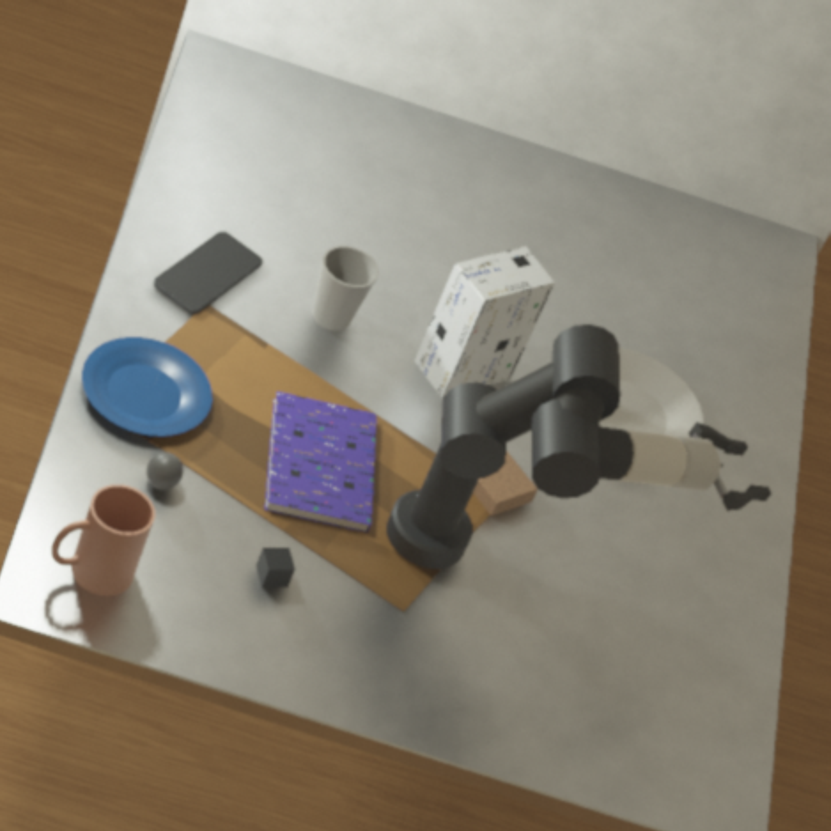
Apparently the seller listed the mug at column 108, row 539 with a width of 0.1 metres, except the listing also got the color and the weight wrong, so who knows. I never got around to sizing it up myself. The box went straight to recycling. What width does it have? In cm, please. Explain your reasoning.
Distance from the camera ≈ 327.6 cm
Endpoints: (86, 516), (137, 562)
Span in pixels = sqrt((137 - 86)^2 + (562 - 516)^2) = 69 px
Focal length ≈ 3020 px
Actual span = distance from the camera * span in pixels / focal length = 327.6 * 69 / 3020 = 7.5 cm
